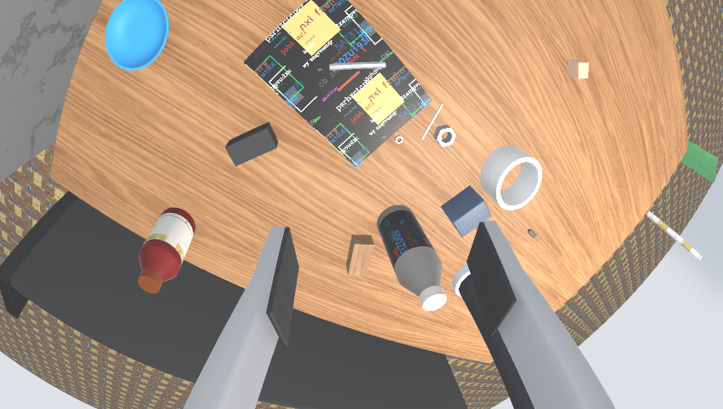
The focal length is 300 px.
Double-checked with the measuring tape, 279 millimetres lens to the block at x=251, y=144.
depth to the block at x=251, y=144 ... 279 millimetres
